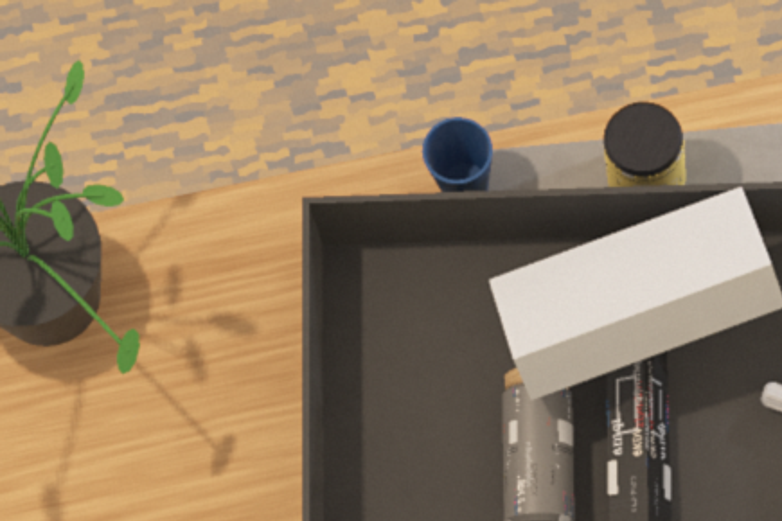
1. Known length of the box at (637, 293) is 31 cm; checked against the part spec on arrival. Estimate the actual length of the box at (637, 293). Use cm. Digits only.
31
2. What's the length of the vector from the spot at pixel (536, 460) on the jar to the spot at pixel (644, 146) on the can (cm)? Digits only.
39
